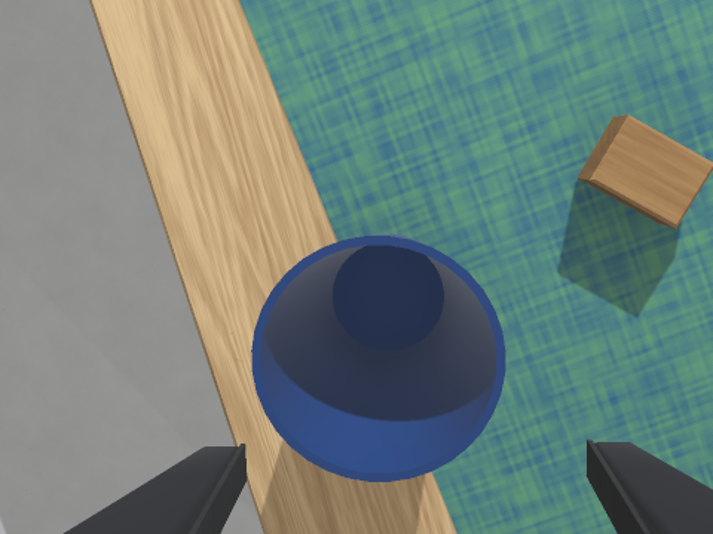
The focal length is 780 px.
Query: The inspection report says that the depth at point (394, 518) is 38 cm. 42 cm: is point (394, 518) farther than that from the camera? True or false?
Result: False.
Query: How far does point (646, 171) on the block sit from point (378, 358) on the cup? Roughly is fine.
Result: 14 cm.
